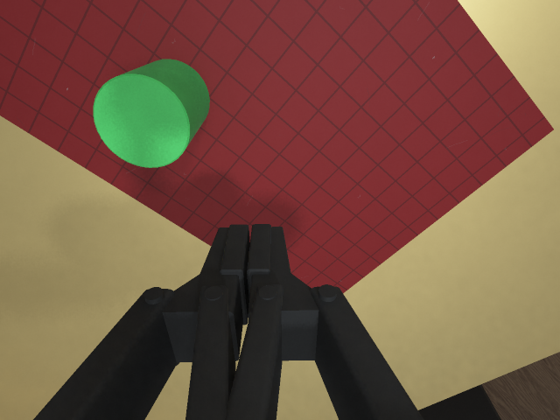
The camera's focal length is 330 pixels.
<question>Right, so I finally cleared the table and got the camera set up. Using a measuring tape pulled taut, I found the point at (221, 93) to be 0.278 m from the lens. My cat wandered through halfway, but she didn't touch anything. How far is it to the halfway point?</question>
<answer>0.139 m</answer>
